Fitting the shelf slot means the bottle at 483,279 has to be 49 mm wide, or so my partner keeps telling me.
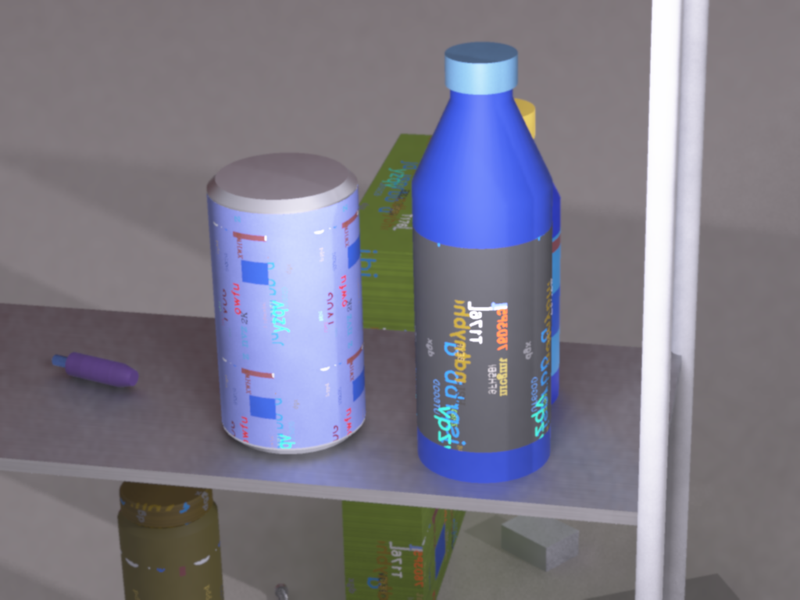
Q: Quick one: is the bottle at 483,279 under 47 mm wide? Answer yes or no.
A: no
